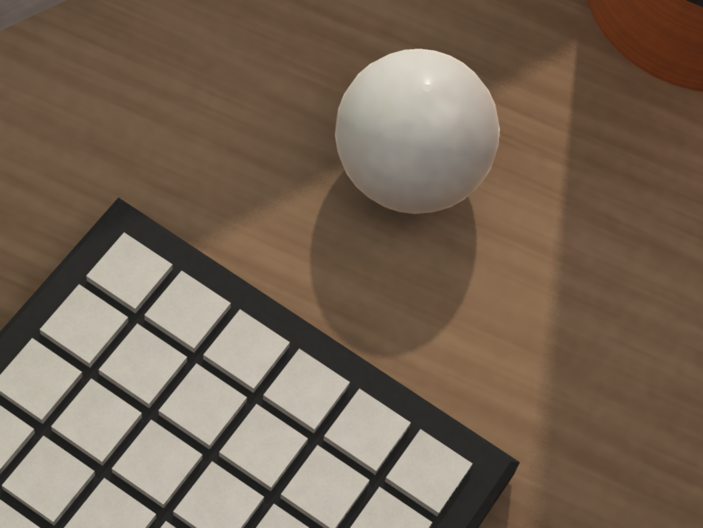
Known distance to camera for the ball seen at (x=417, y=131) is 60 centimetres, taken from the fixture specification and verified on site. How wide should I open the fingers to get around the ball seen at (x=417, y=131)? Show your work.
Distance from the camera = 60.0 cm (as stated)
Edge pixels: (340, 105), (494, 157)
Apparent size = sqrt((494 - 340)^2 + (157 - 105)^2) = 163 px
Focal length ≈ 1720 px
Real size = distance from the camera * apparent size / focal length = 60.0 * 163 / 1720 = 5.7 cm
